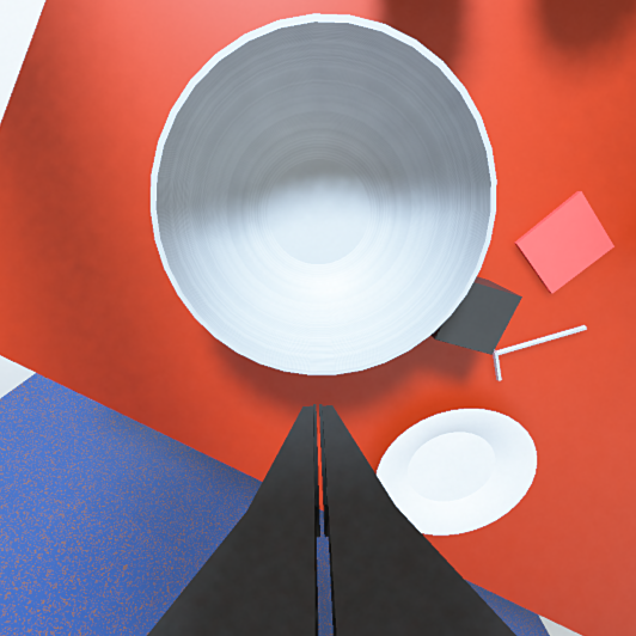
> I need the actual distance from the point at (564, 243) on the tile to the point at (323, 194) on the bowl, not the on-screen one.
~20.2 centimeters
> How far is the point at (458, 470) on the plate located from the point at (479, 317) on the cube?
~19.7 centimeters
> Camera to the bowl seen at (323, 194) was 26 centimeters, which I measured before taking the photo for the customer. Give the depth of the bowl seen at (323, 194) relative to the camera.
26 centimeters
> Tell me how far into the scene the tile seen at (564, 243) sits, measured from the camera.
~28.4 centimeters
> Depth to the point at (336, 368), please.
~23 centimeters
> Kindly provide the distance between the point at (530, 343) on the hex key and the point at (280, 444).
~25.3 centimeters
